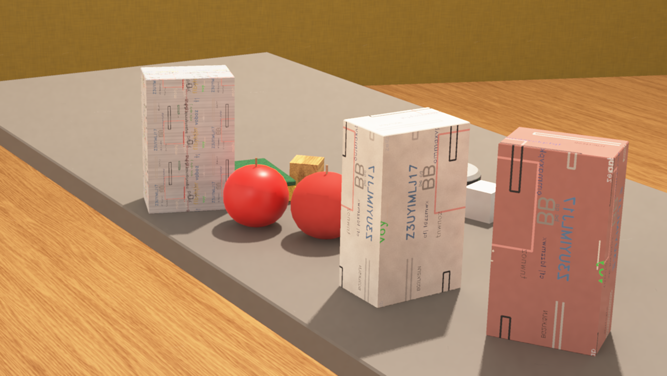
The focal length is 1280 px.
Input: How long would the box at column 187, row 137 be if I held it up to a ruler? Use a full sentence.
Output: The longest visible dimension of the box at column 187, row 137 is 0.5 ft.
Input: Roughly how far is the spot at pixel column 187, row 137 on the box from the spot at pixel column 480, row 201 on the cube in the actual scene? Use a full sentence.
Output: In the real scene, the spot at pixel column 187, row 137 on the box and the spot at pixel column 480, row 201 on the cube are separated by 1.1 ft, point to point.
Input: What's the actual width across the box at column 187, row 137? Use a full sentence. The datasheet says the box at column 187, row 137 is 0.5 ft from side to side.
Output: Measured across, the box at column 187, row 137 comes to 0.5 ft.
